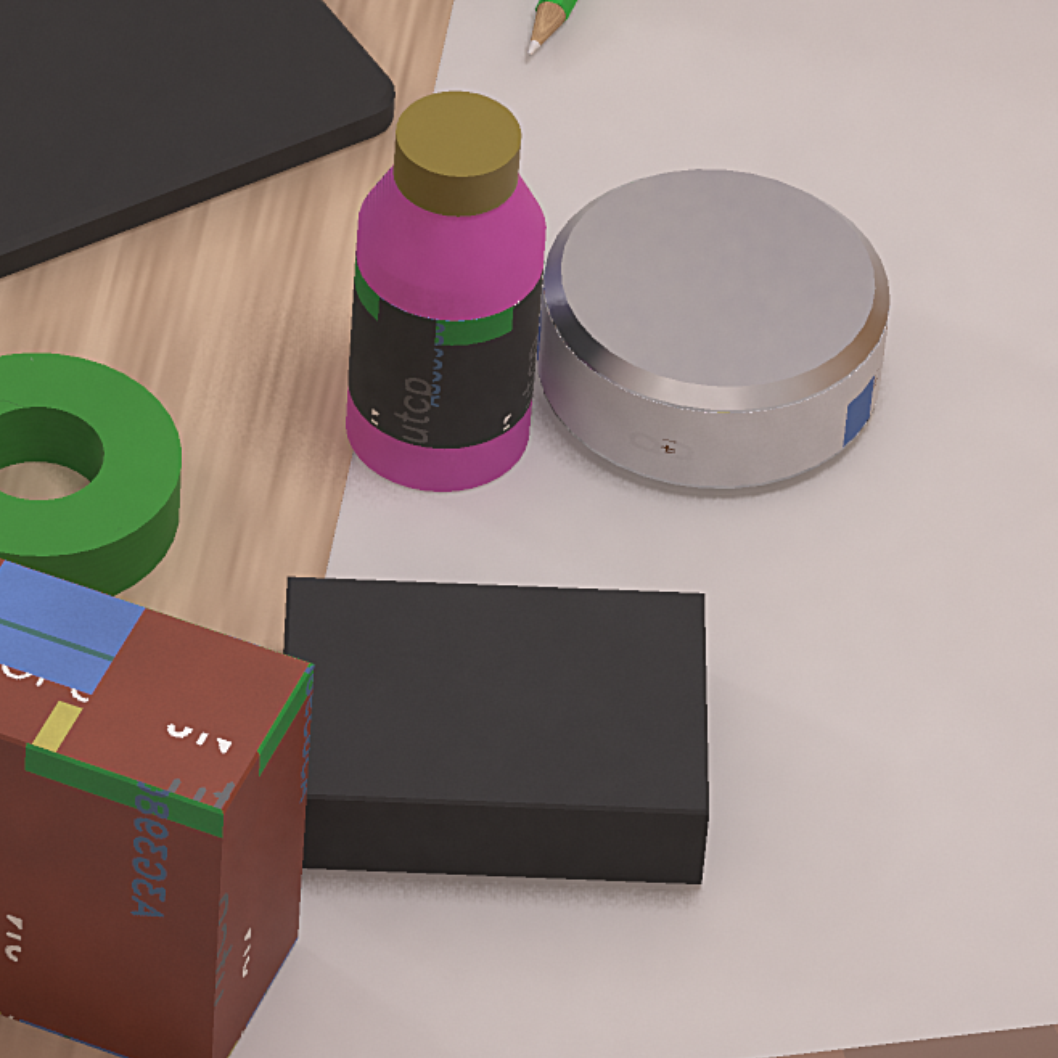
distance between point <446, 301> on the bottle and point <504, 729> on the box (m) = 0.11
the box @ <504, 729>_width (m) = 0.09
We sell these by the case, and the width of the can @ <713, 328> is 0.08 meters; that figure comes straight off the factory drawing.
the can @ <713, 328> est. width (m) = 0.08
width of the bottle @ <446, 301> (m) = 0.04
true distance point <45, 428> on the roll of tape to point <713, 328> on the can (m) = 0.16
